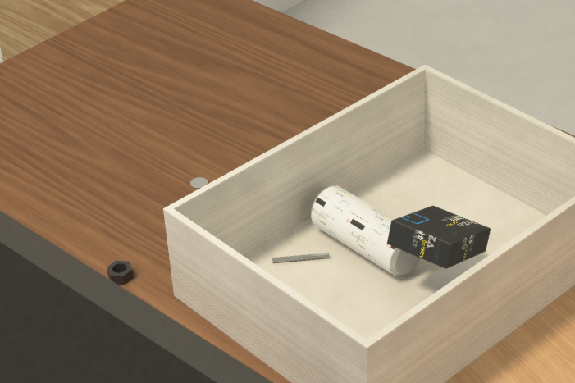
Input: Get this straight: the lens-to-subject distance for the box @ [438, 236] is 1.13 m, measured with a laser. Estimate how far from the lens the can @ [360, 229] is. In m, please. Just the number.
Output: 1.21
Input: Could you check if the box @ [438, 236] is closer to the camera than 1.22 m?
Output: yes
